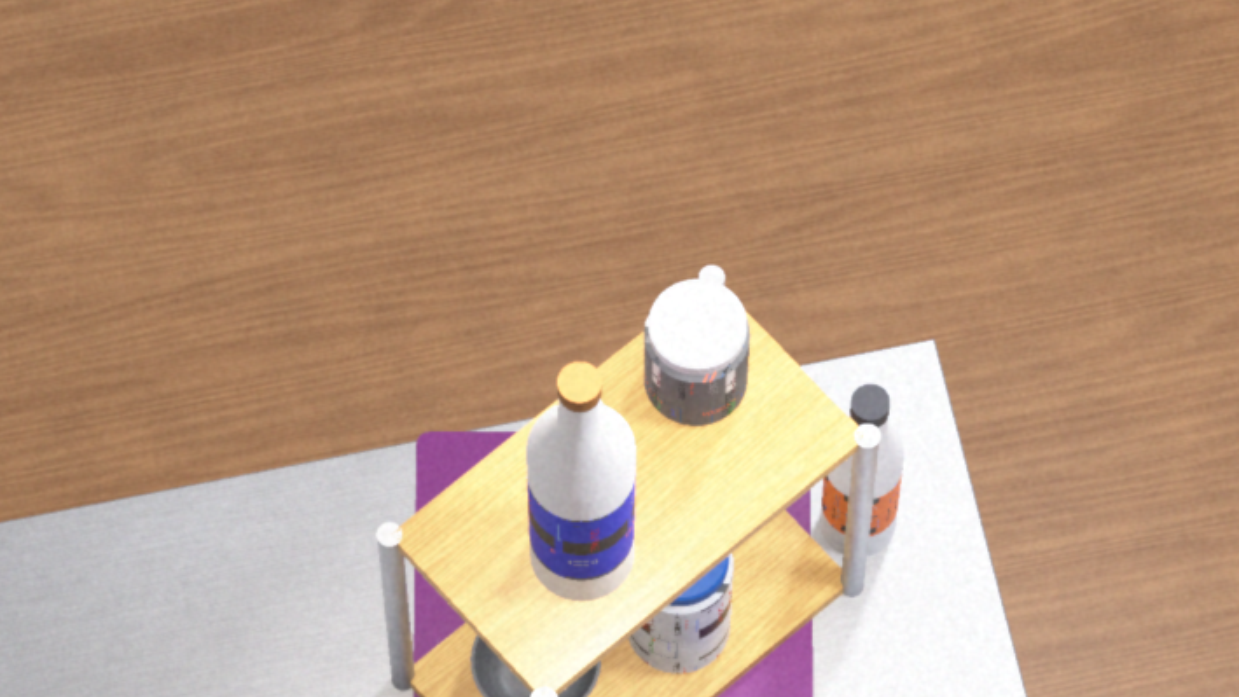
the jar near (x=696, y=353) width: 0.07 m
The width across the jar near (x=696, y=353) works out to 0.07 m.
